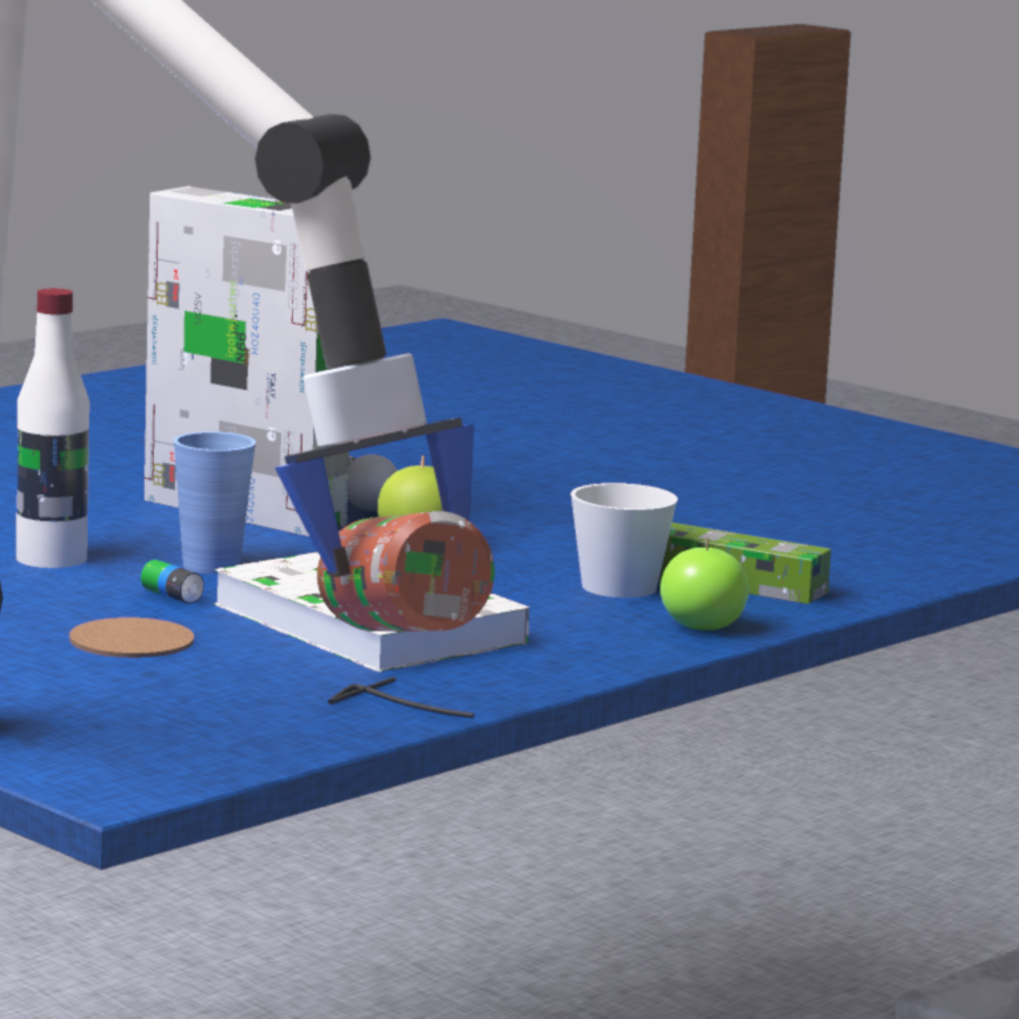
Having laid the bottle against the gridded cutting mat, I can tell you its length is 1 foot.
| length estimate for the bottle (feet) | 1 |
